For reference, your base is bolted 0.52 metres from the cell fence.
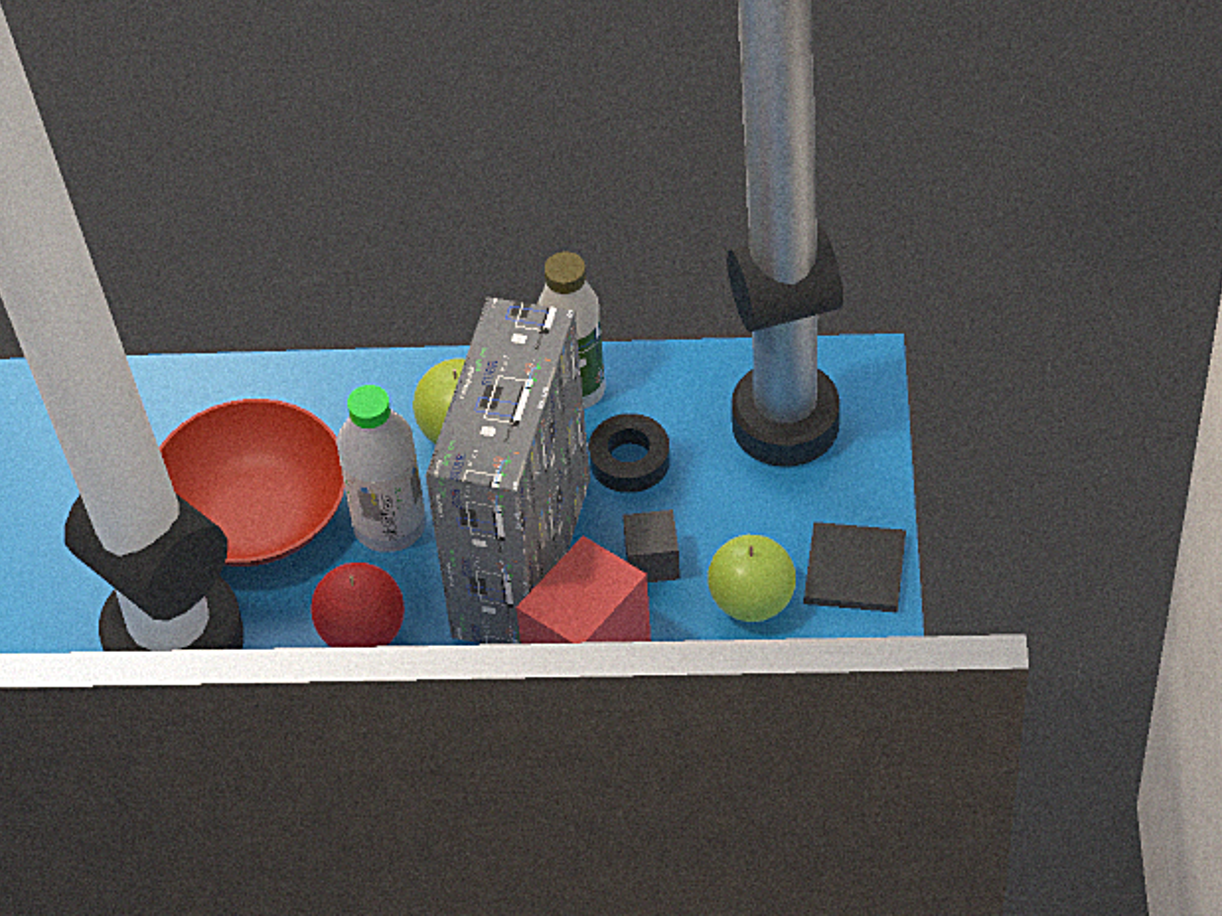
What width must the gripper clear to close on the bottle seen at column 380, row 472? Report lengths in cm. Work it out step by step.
Depth ≈ 229.4 cm
Opposite edges: (344, 474), (416, 462)
Apparent size = √((416 − 344)² + (474 − 462)²) = 73 px
Focal length ≈ 3150 px
Actual size = depth × apparent size ÷ focal length = 229.4 × 73 ÷ 3150 = 5.3 cm
